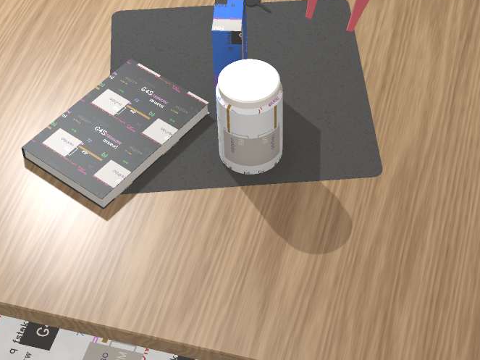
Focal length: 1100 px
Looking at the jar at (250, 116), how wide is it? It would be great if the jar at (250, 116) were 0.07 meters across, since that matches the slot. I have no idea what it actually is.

Probably around 0.08 meters.

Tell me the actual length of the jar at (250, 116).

Maybe 0.16 meters.

